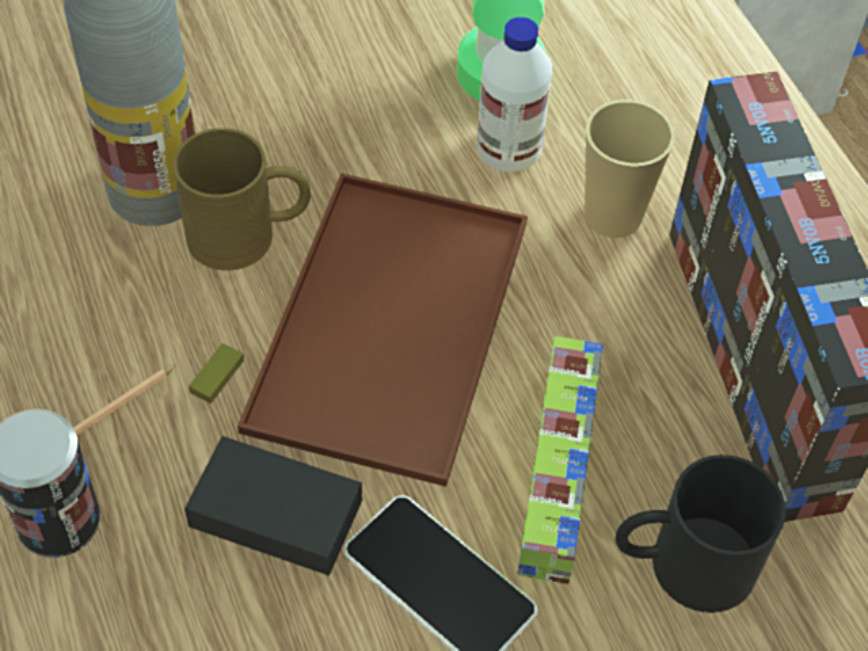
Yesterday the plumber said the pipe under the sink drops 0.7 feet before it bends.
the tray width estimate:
0.6 feet.
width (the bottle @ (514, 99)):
0.2 feet.
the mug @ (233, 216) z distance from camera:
4.2 feet.
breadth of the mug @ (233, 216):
0.4 feet.
